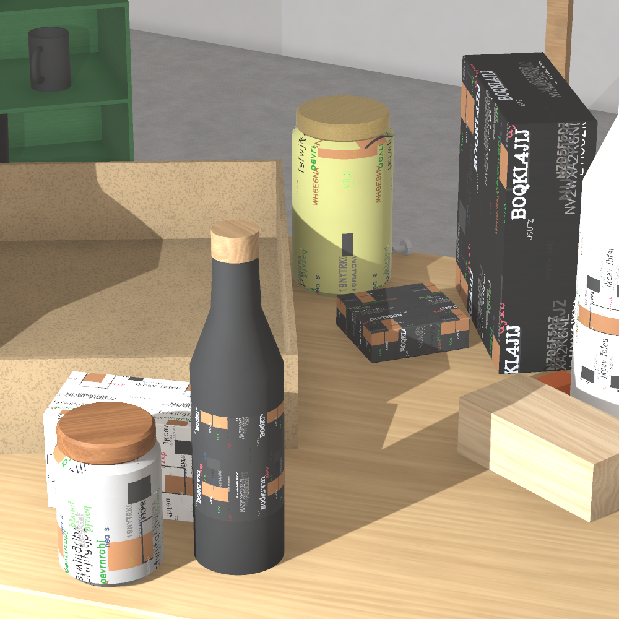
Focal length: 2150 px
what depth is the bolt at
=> 6.2 ft
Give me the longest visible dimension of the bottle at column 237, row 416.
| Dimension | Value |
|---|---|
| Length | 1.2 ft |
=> 1.2 ft
